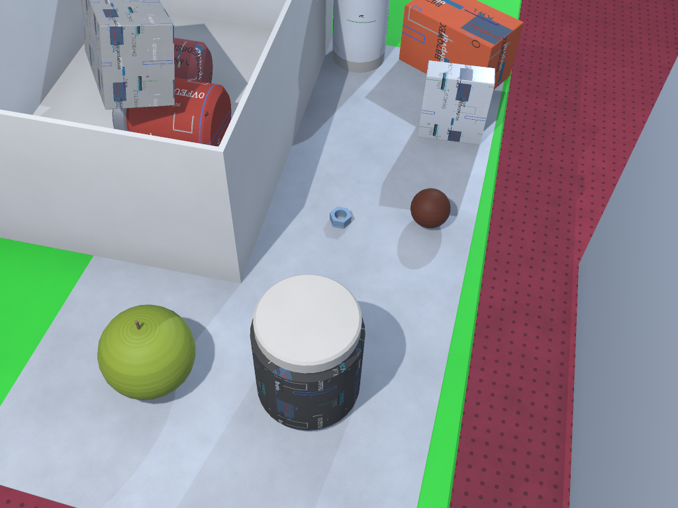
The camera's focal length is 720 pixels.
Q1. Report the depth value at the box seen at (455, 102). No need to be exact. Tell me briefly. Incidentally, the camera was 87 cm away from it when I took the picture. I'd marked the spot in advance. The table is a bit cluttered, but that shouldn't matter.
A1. Depth: 87 cm.

